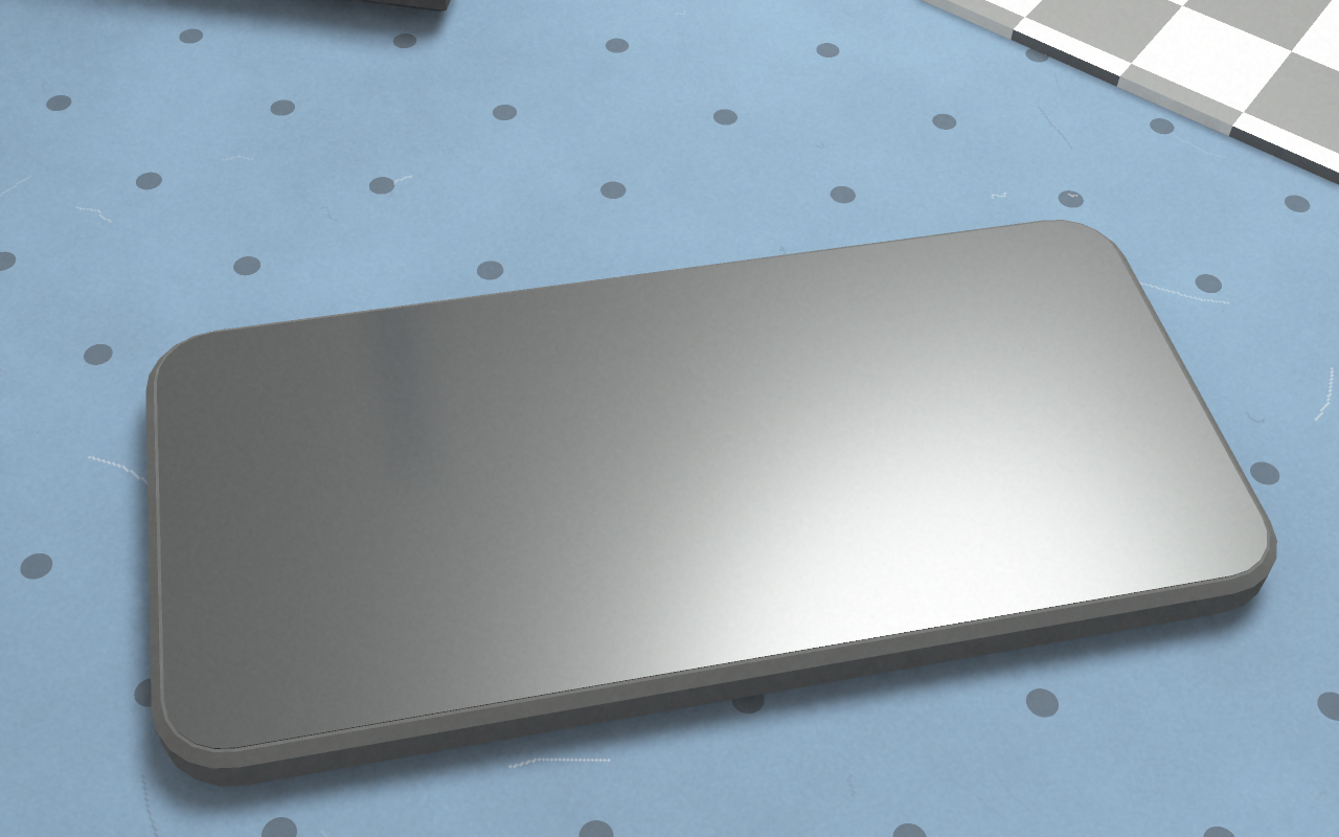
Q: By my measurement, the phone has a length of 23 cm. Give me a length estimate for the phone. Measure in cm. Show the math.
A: True size = 23.0 cm (given)
There's nothing to calculate: the length is 23.0 cm.
